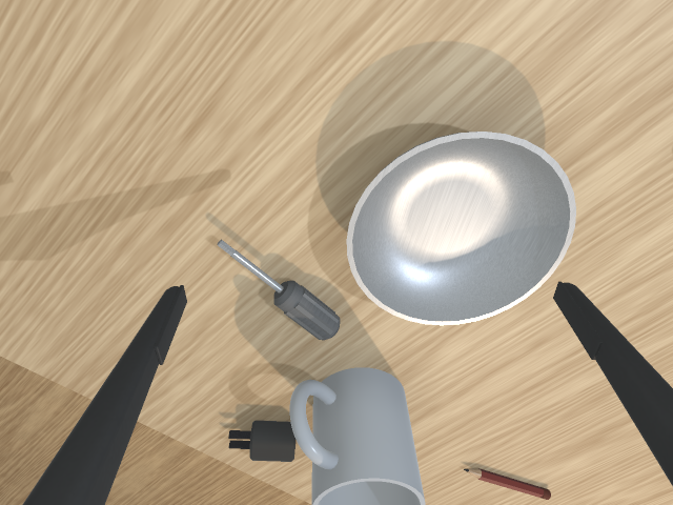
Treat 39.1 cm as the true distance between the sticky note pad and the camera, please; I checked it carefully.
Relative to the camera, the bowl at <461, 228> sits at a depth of 26.4 cm.
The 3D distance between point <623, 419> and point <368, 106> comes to 33.2 cm.
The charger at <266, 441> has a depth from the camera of 34.6 cm.
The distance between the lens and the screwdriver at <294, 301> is 27.3 cm.
